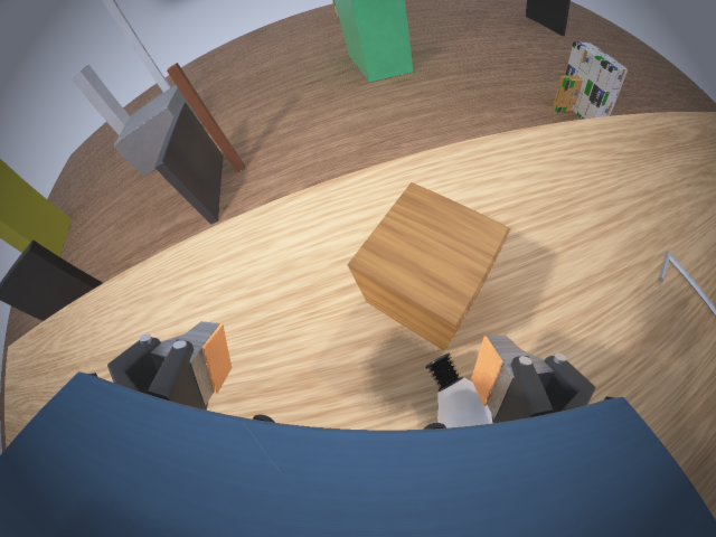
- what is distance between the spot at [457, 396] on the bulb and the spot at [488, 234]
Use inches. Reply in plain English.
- In the real scene, the spot at [457, 396] on the bulb and the spot at [488, 234] are separated by 2.7 in, point to point.
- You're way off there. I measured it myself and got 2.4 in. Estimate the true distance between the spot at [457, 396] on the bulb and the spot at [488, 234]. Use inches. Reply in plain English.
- The direct distance between the spot at [457, 396] on the bulb and the spot at [488, 234] works out to 2.4 in.
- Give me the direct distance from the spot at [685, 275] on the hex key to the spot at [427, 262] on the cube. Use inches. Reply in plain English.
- The spot at [685, 275] on the hex key and the spot at [427, 262] on the cube are 7.4 in apart.
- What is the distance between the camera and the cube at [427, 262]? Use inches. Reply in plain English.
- The camera is separated from the cube at [427, 262] by 3.8 in.
